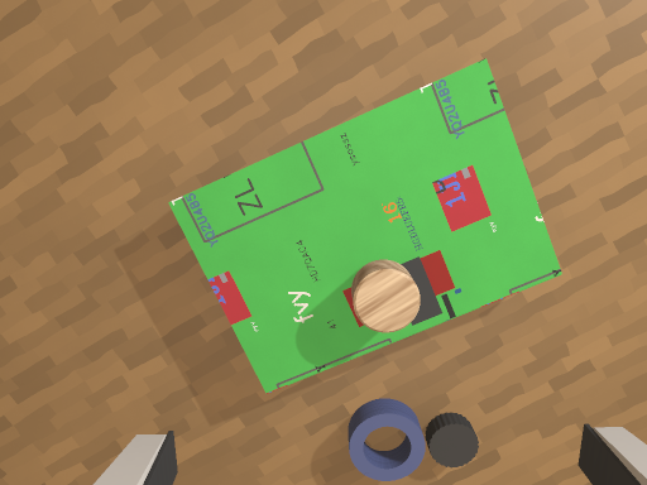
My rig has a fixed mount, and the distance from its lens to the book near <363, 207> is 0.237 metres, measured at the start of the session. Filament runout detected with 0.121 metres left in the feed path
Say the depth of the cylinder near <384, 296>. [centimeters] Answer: approx. 22.6 cm
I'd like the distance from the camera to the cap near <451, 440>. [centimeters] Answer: approx. 27.8 cm
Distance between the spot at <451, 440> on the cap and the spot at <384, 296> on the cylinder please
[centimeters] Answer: approx. 11.2 cm
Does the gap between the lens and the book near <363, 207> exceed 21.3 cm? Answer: yes
